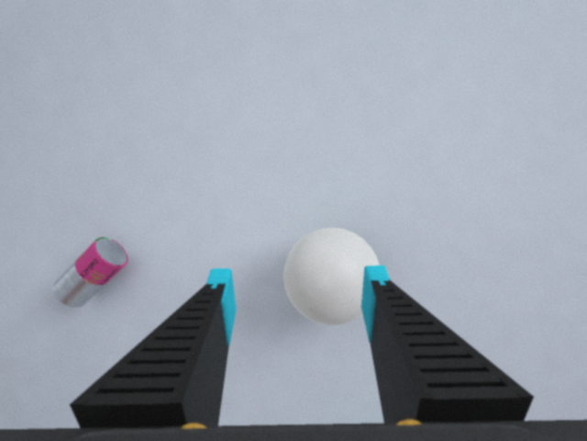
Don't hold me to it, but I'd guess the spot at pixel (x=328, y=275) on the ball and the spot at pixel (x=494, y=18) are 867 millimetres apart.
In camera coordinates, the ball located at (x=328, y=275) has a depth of 239 millimetres.
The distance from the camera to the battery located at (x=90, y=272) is 332 millimetres.
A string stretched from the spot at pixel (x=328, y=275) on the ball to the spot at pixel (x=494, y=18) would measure 206 millimetres.
